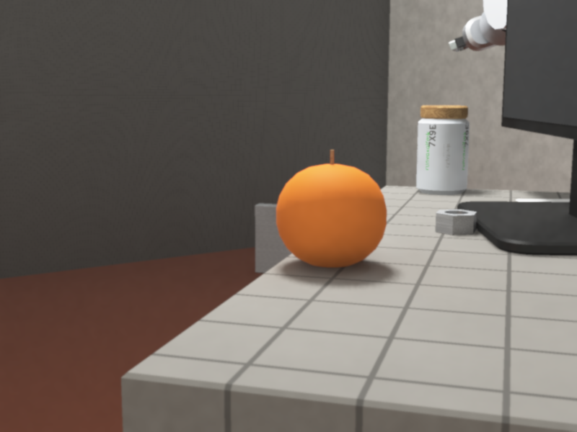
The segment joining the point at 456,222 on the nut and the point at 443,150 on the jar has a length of 259 mm.
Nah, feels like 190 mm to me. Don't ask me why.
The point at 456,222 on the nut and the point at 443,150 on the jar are 259 mm apart.
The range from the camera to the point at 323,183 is 491 mm.
